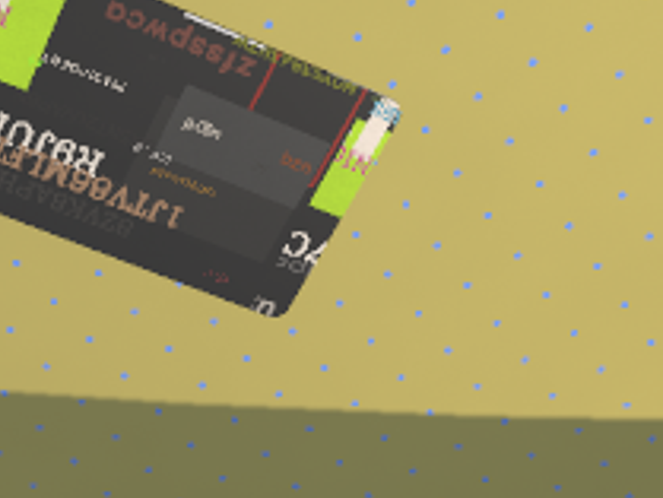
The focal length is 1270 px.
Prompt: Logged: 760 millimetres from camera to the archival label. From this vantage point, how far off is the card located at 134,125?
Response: The card located at 134,125 sits about 239 millimetres away.

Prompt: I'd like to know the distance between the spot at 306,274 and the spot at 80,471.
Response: I get 71 millimetres.

